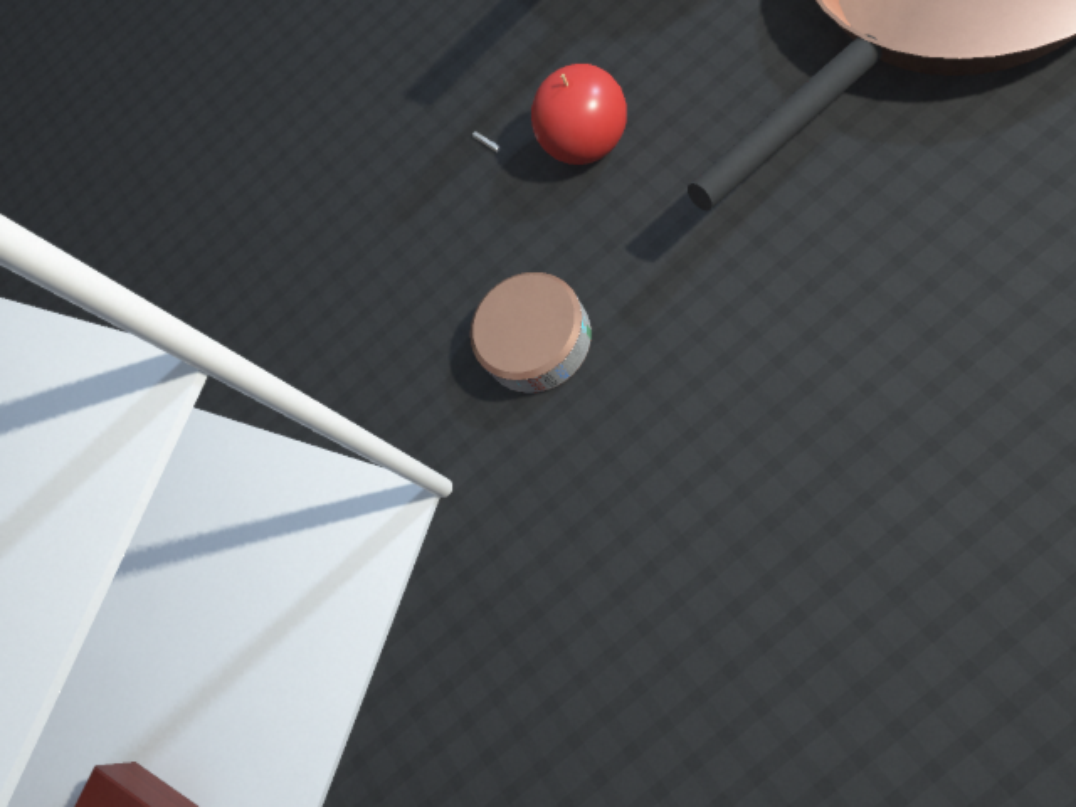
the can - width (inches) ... 3.2
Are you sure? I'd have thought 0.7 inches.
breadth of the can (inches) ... 3.2
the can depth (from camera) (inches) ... 22.3
